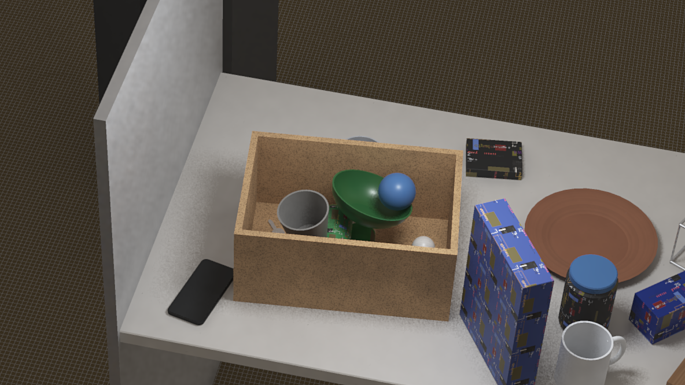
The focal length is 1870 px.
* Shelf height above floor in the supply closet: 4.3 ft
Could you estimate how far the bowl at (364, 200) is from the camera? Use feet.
11 ft
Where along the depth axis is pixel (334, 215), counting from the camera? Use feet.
10.8 ft
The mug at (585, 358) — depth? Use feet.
10.1 ft
